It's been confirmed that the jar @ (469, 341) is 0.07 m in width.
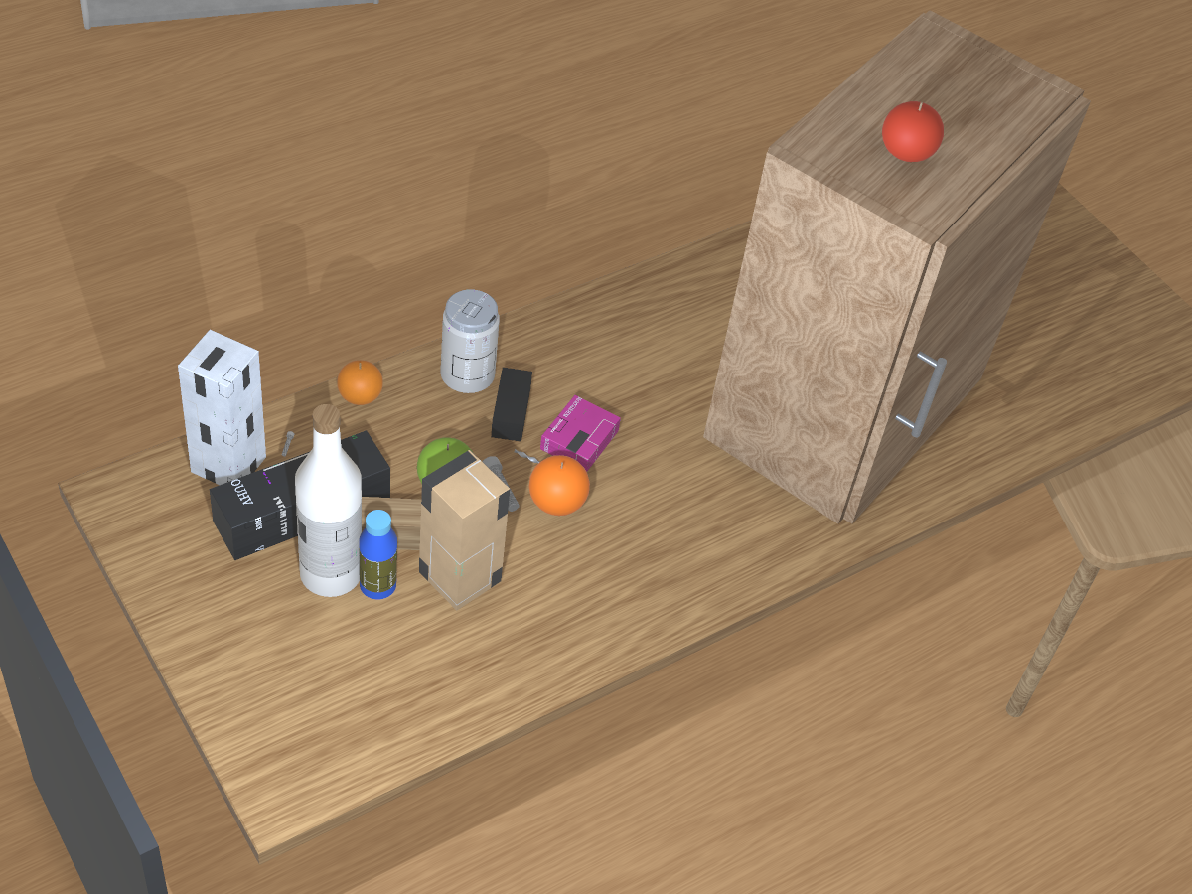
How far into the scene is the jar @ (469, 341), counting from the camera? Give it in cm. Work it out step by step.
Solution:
Real size ≈ 7.0 cm, as given
Opposite edges: (442, 339), (497, 343)
Apparent size = √((497 - 442)² + (343 - 339)²) = 55 px
Focal length ≈ 1810 px
Depth = focal length × real size / apparent size = 1810 × 7.0 / 55 = 230.4 cm
